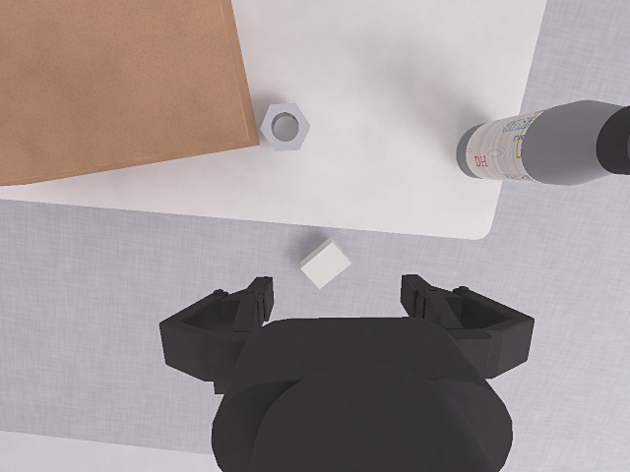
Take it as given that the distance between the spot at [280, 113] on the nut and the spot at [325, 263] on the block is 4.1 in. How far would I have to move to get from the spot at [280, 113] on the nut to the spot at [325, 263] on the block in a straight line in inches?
4.1 in

